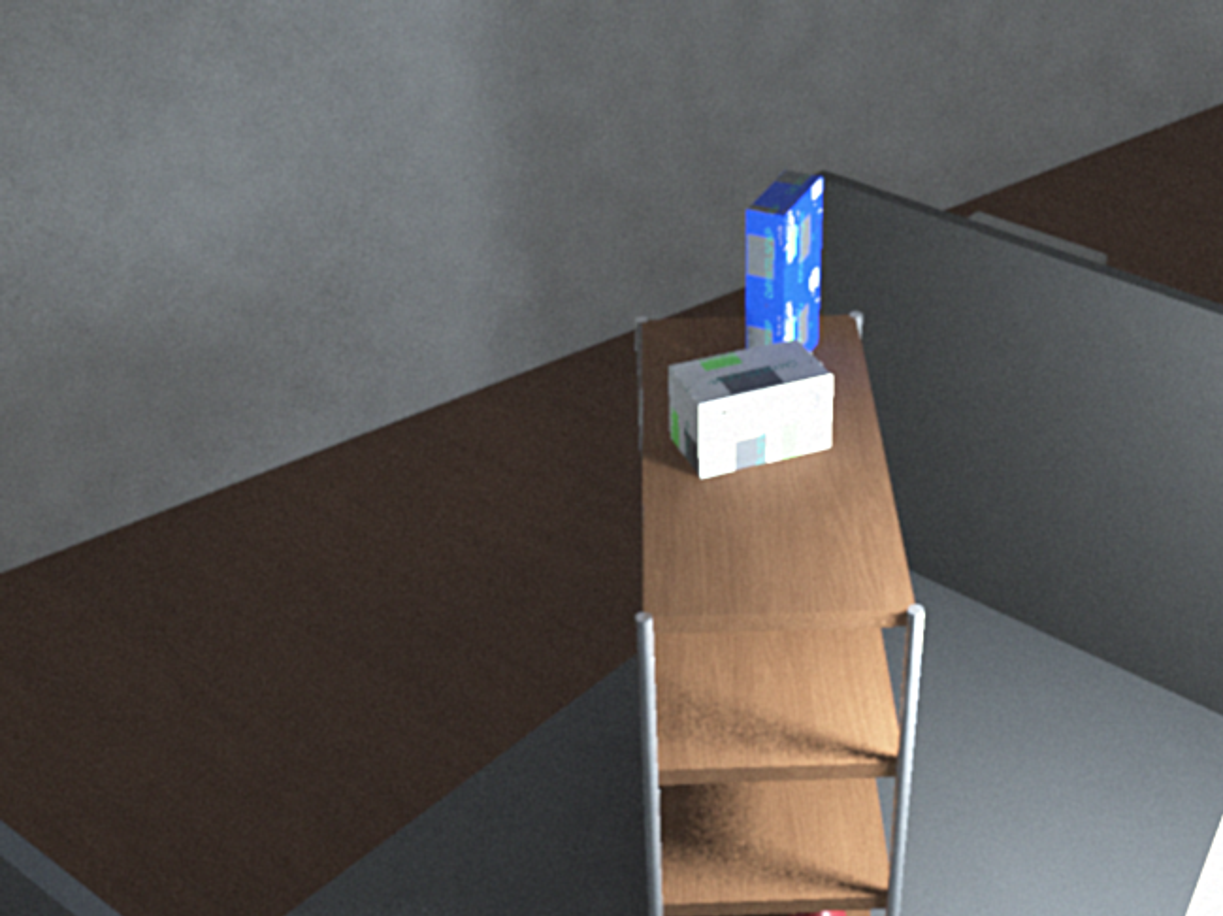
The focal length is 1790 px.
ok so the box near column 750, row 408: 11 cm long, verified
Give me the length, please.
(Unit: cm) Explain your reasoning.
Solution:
Real size ≈ 11.0 cm (given)
There's nothing to calculate: the length is 11.0 cm.
